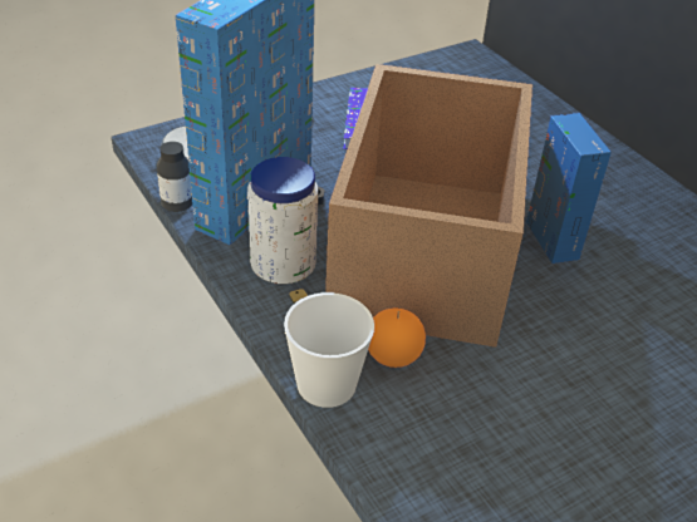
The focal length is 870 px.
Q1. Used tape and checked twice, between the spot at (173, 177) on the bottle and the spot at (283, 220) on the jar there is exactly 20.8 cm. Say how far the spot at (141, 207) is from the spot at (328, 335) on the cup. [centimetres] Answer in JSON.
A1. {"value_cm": 148.7}

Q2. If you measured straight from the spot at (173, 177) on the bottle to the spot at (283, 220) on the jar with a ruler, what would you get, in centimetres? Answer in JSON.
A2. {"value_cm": 20.8}

